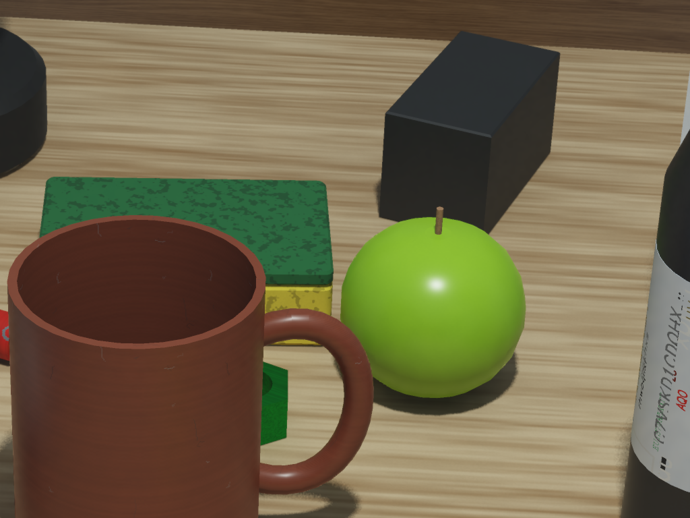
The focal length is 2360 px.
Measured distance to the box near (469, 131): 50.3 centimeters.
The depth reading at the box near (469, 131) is 50.3 centimeters.
